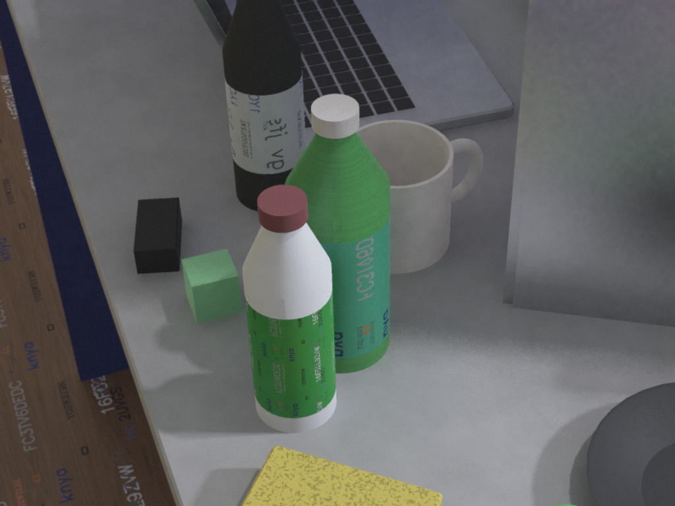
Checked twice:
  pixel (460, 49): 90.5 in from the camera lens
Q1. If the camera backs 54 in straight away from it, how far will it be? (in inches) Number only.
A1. 144.5

